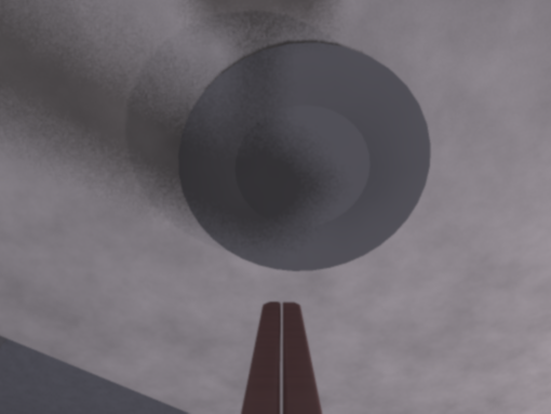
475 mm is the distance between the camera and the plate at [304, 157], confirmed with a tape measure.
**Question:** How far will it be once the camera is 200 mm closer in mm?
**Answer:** 275

